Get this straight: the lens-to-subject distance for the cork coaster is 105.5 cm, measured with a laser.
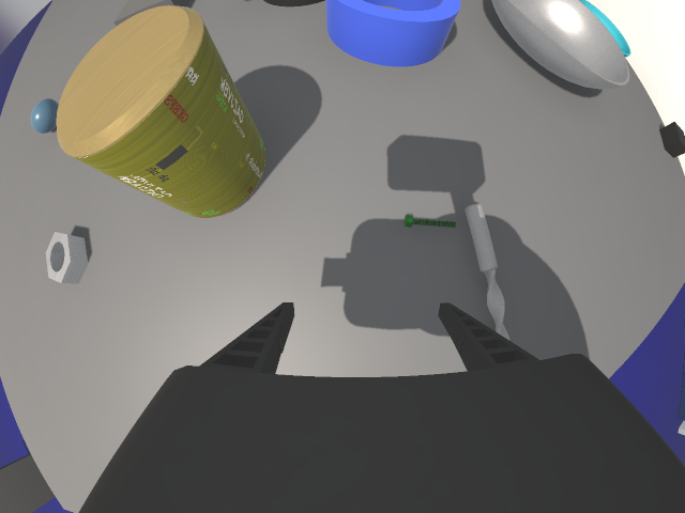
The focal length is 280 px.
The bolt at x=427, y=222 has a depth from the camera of 16.5 cm.
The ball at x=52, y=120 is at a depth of 16.1 cm.
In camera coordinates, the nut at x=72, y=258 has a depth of 14.6 cm.
